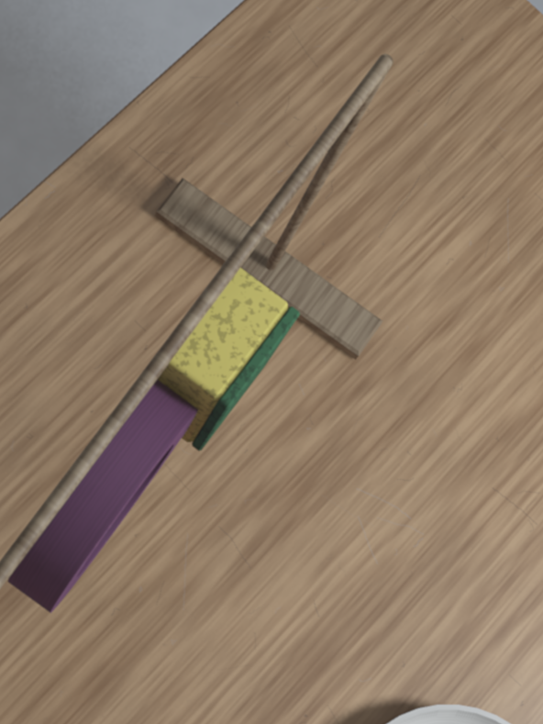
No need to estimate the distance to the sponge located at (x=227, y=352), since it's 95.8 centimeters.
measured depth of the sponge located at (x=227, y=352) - 95.8 centimeters
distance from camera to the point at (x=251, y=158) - 142.5 centimeters
